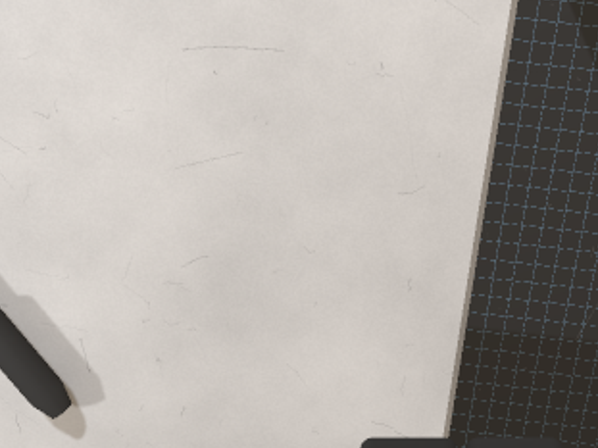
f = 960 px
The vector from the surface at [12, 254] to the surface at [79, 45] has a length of 2.6 in.
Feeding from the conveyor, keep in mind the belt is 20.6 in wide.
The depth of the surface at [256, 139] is 10.5 in.
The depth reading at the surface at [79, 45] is 10.3 in.
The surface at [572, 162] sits 38.5 in from the camera.
